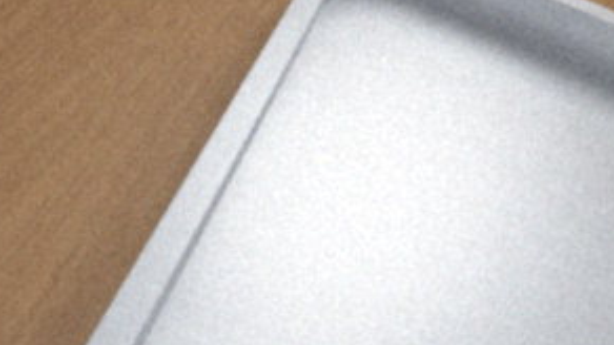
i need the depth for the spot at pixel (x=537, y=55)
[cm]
24.5

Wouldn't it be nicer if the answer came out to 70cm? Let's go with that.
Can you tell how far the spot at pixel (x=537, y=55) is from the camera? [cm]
24.5

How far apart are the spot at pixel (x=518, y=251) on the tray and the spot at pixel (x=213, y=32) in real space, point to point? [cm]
12

